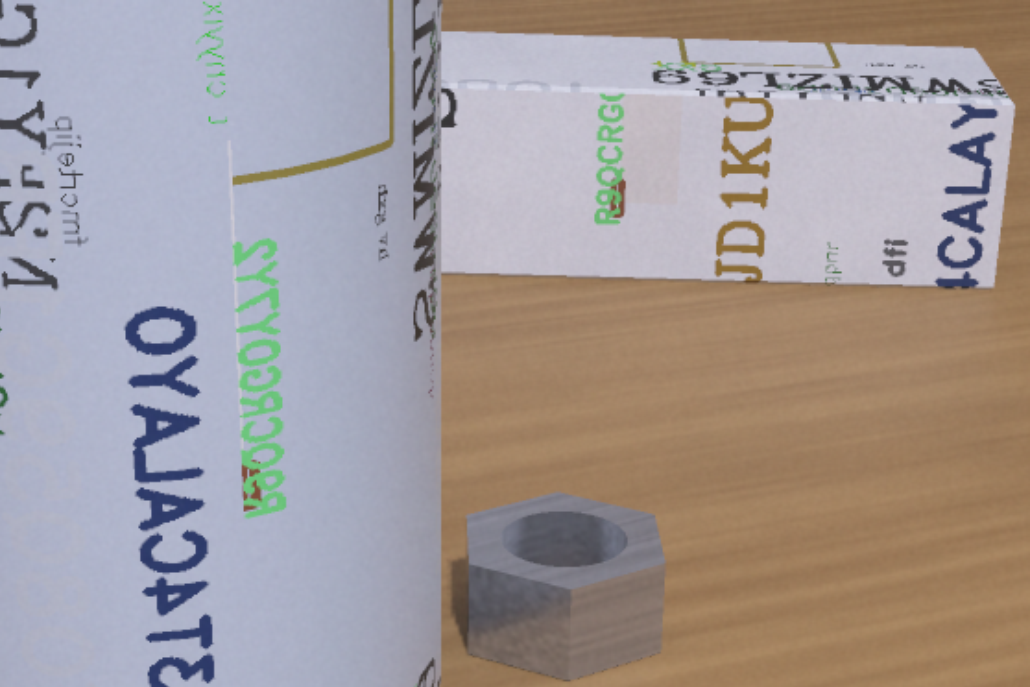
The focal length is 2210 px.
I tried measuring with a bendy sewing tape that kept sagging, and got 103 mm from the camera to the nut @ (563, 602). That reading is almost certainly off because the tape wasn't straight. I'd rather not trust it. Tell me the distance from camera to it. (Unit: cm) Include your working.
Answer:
Real size ≈ 2.6 cm
Endpoints: (465, 582), (662, 590)
Size in pixels = √((662 − 465)² + (590 − 582)²) = 197 px
Distance = focal length × real size ÷ size in pixels = 2210 × 2.6 ÷ 197 = 29.2 cm
